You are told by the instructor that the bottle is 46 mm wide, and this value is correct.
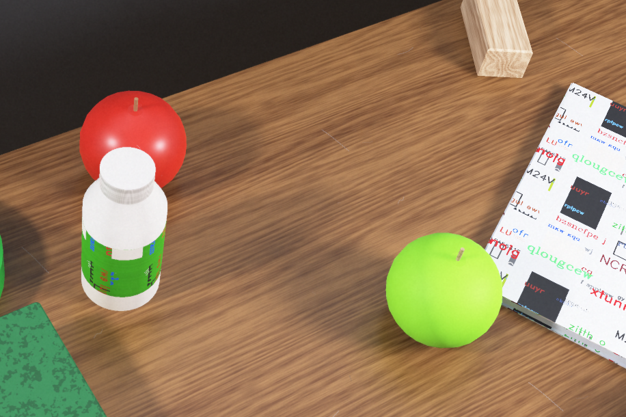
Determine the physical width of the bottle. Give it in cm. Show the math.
Actual size = 4.6 cm (given)
There's nothing to calculate: the width is 4.6 cm.
